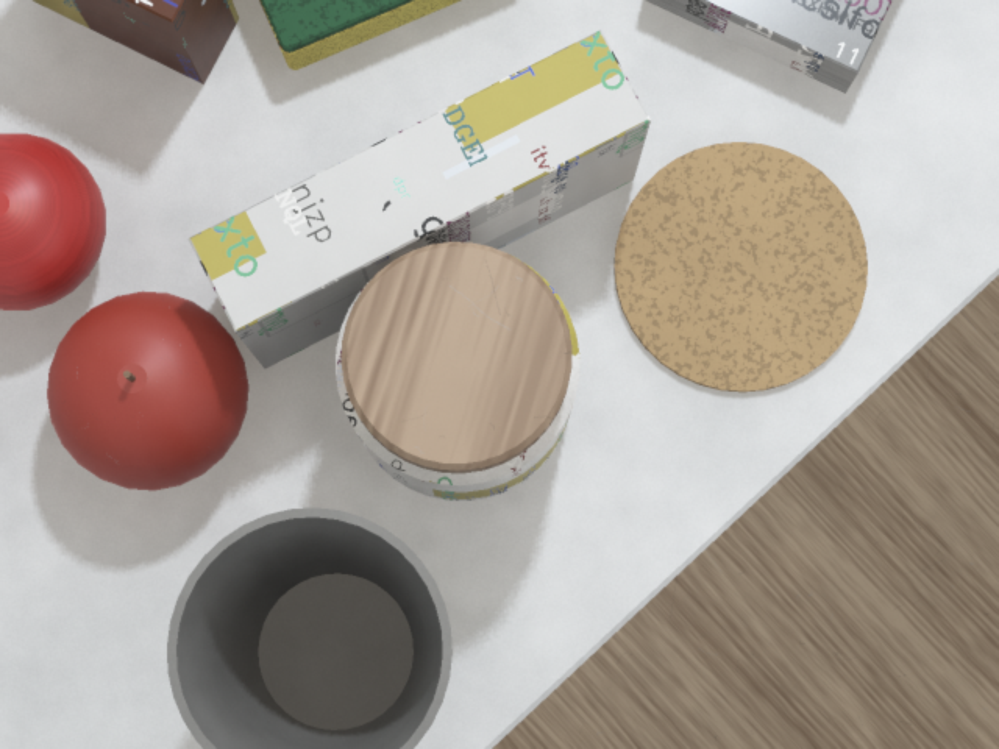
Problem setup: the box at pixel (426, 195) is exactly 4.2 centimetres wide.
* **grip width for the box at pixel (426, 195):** 4.2 centimetres.
